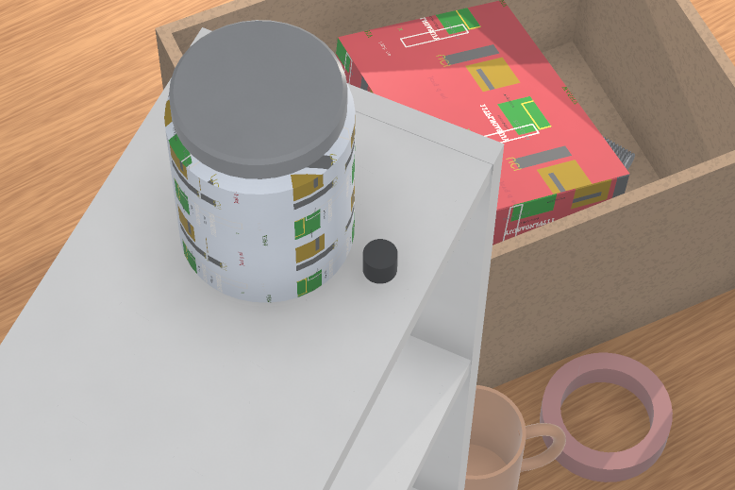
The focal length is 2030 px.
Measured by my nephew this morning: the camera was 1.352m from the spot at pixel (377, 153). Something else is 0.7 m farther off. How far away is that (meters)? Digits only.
2.052
